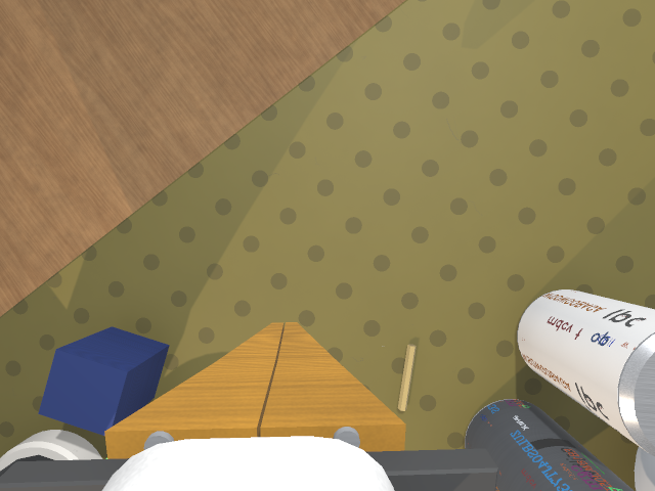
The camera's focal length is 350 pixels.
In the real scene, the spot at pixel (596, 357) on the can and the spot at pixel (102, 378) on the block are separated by 0.31 meters, point to point.
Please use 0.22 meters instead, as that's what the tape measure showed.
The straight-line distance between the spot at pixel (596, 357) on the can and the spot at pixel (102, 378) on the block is 0.22 meters.
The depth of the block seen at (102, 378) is 0.17 meters.
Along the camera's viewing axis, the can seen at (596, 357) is 0.14 meters out.
